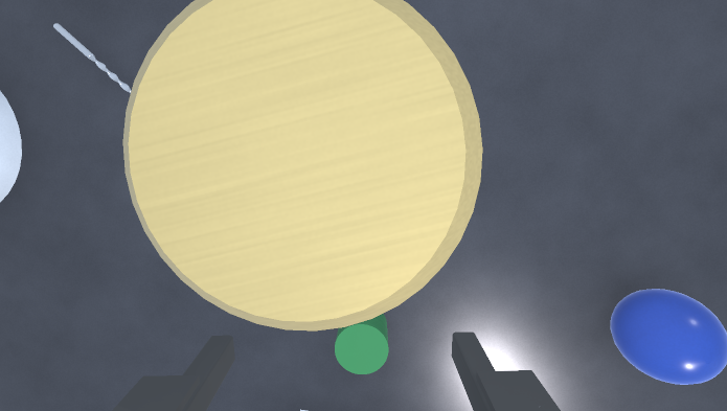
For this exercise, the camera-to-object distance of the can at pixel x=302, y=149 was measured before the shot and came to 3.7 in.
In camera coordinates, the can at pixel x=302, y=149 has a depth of 3.7 in.
